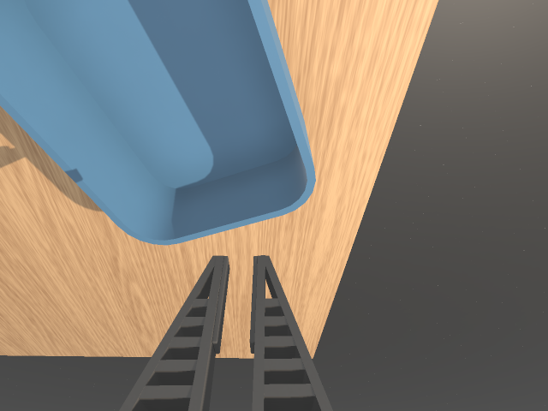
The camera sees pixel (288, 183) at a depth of 25.5 cm.
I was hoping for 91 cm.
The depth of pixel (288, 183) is 25.5 cm.
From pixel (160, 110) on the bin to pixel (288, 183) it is 12.5 cm.
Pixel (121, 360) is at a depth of 238.7 cm.
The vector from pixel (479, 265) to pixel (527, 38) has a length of 117 cm.
